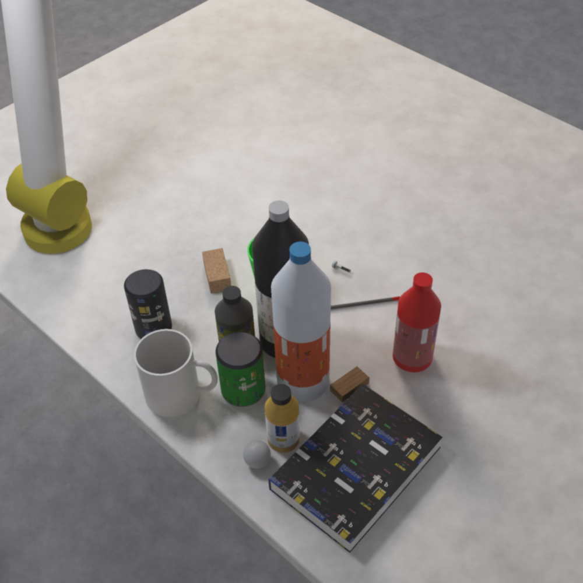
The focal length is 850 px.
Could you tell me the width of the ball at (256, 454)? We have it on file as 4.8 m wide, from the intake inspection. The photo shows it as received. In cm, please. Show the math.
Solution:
4.8 m can't be right, so I'll go by the picture.
Distance ≈ 128.6 cm
Edges: (243, 454), (270, 454)
Span in pixels = 270 - 243 = 27 px
Actual span = distance * span in pixels / focal length = 128.6 * 27 / 850 = 4.1 cm
